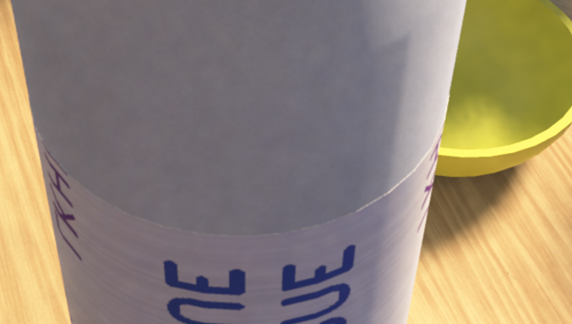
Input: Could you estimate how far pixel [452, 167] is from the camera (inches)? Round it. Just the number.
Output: 15
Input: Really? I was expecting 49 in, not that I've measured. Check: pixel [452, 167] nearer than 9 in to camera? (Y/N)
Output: N
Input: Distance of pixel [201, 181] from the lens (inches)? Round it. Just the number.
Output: 7
